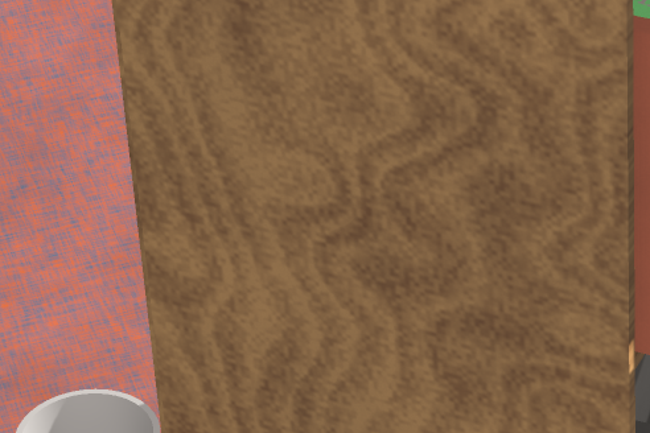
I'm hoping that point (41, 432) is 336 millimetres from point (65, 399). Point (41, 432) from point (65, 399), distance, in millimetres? 18 millimetres.
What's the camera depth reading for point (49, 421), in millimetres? 1551 millimetres.
